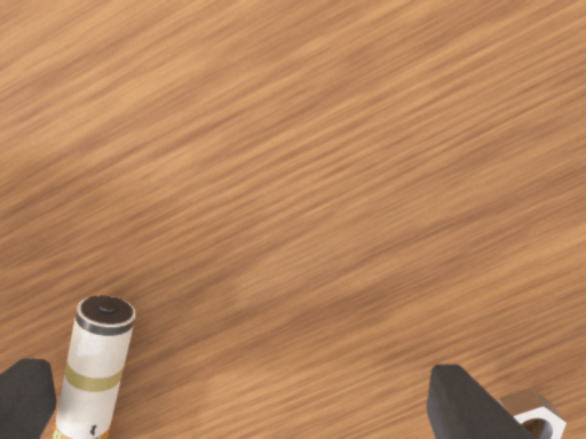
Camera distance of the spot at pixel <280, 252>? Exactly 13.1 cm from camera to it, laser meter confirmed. 13.1 cm
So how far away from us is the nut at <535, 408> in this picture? 13.9 cm
